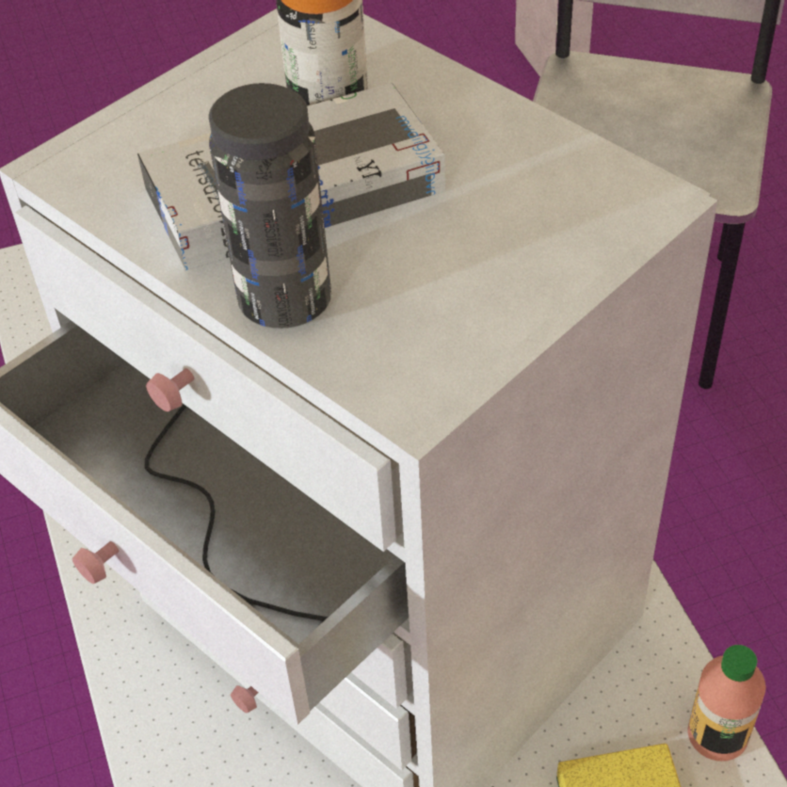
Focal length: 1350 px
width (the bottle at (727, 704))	5.7cm.
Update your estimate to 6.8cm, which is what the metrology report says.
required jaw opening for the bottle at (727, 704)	6.8cm.
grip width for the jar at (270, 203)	7.2cm.
